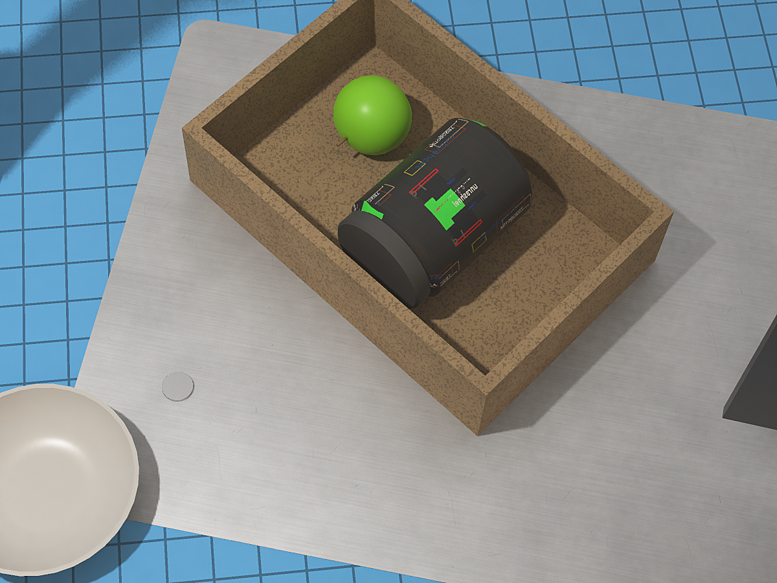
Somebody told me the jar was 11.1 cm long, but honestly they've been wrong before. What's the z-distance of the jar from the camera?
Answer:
111.3 cm
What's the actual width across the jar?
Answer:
8.7 cm
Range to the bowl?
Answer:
110.6 cm
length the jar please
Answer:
13.6 cm
